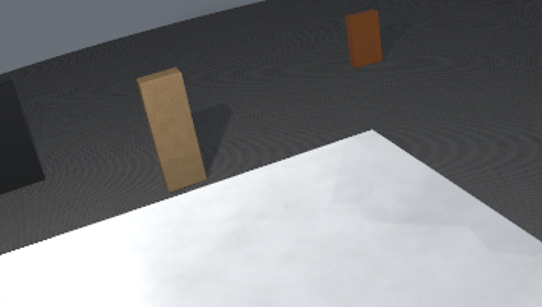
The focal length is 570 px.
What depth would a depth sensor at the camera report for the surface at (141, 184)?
Its depth is about 86.2 inches.

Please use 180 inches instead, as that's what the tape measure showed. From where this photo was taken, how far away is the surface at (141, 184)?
It's 180 inches.

